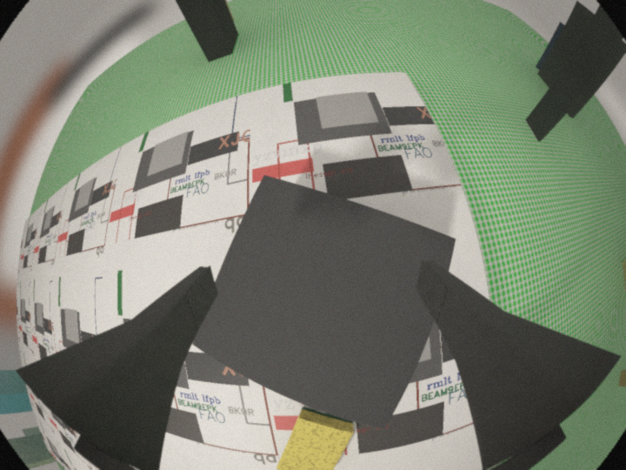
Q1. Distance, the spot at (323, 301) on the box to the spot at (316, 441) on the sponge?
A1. 15.6 cm or so.

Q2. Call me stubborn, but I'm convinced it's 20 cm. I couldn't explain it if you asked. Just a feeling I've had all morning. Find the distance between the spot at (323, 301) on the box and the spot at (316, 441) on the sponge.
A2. I get 15.6 cm.

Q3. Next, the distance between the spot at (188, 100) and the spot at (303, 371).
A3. ~179.6 cm

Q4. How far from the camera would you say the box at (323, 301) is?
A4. About 15.5 cm.

